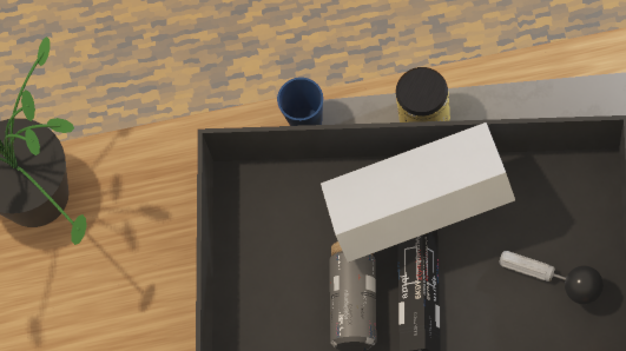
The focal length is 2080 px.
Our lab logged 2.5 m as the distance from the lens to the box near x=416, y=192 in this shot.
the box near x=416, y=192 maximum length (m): 0.22
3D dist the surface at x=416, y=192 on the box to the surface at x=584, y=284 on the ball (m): 0.23
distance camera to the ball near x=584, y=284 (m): 2.54
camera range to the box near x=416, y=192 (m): 2.5
